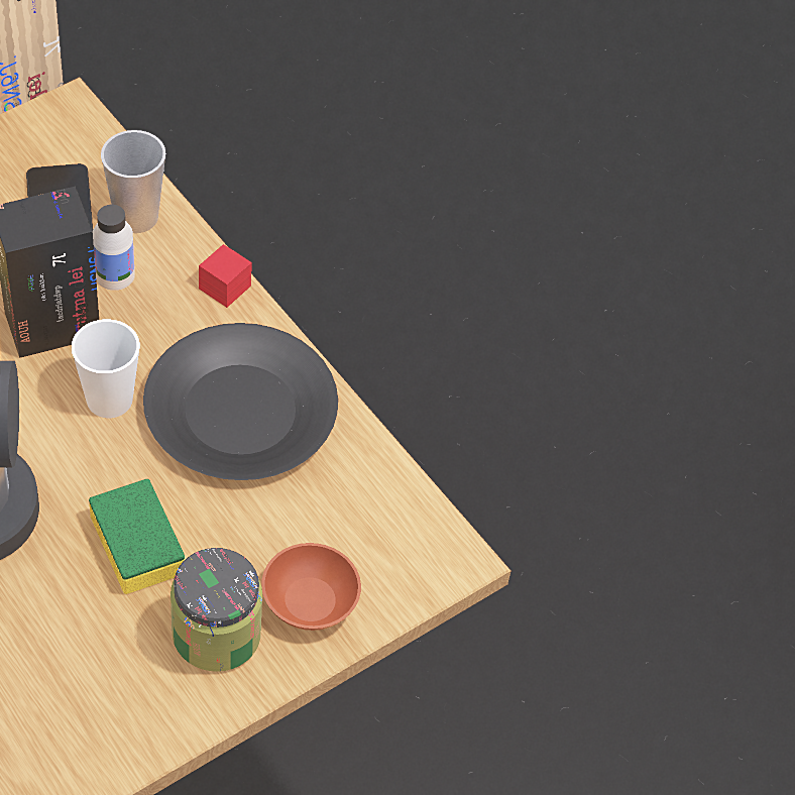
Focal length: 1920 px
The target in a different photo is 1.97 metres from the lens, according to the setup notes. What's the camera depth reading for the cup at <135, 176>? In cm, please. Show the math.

True size ≈ 5.9 cm
Endpoints: (107, 181), (161, 181)
Size in the image = 161 − 107 = 54 px
Depth = focal length × true size ÷ size in the image = 1920 × 5.9 ÷ 54 = 209.8 cm
